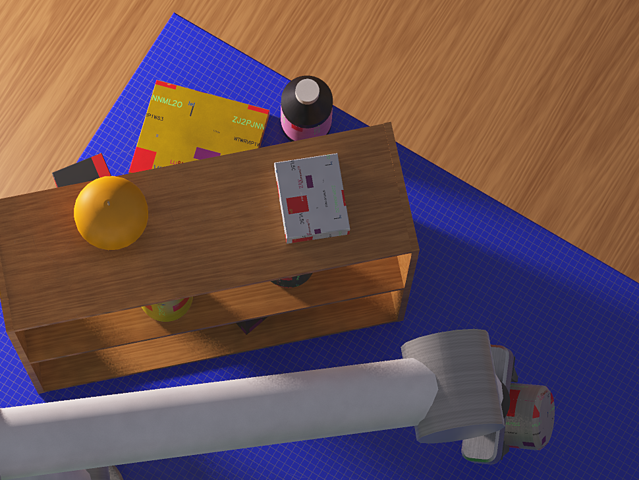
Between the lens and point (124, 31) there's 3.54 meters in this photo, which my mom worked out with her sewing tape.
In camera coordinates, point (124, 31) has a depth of 3.54 meters.
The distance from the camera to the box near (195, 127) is 2.83 meters.
